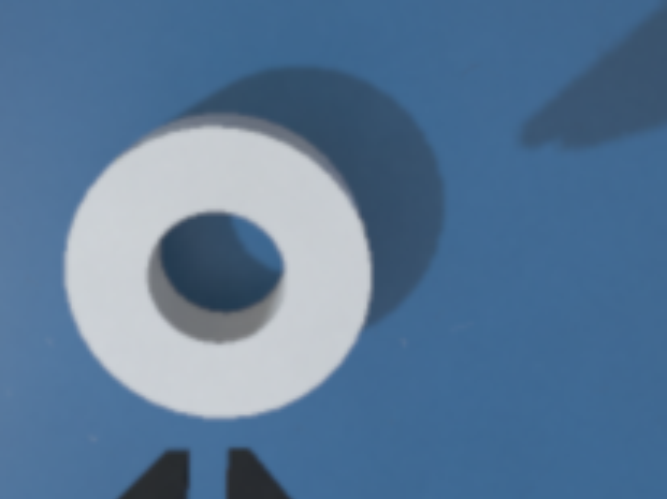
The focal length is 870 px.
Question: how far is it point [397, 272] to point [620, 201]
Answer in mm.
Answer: 55mm.

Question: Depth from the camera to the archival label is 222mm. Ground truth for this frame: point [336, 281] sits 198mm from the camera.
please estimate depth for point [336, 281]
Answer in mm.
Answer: 198mm.

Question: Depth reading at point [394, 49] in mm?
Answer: 202mm.

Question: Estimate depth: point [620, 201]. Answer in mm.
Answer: 215mm.

